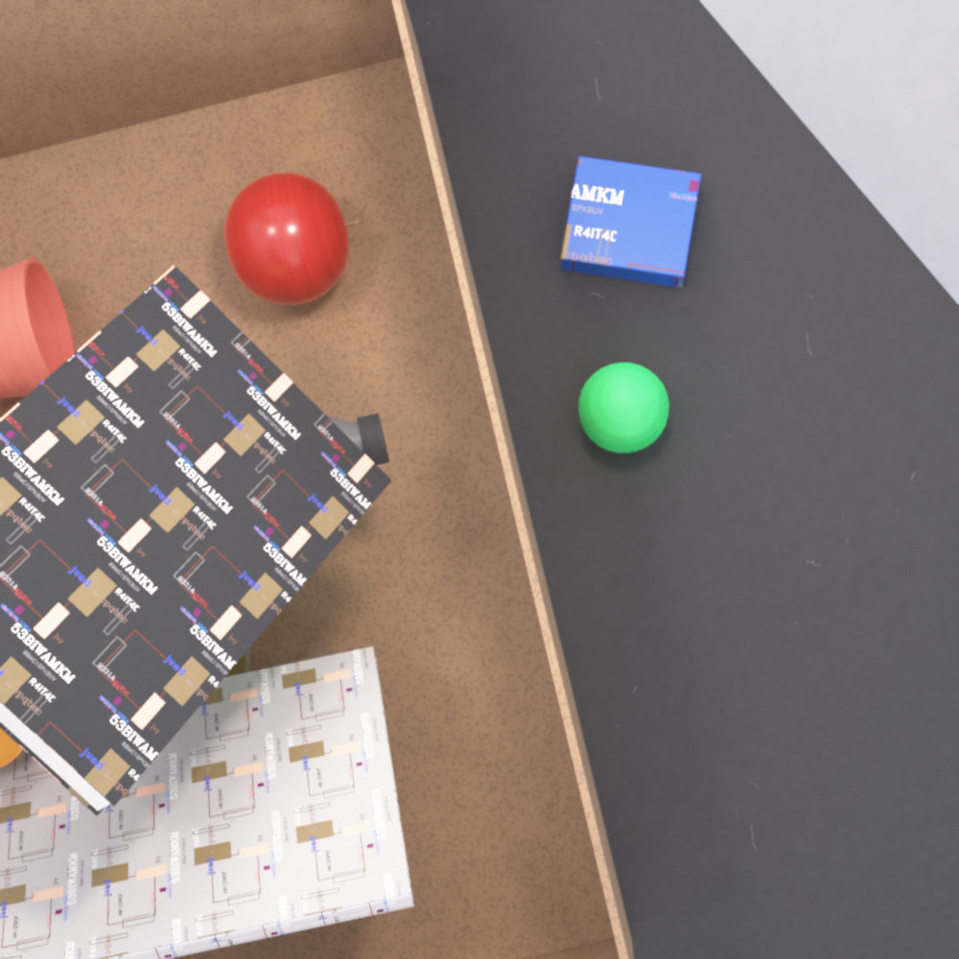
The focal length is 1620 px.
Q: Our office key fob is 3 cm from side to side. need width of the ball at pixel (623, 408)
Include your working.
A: Depth ~ 100.6 cm
Endpoints: (579, 407), (667, 407)
Size in pixels = 667 - 579 = 88 px
Physical size = depth * size in pixels / focal length = 100.6 * 88 / 1620 = 5.5 cm
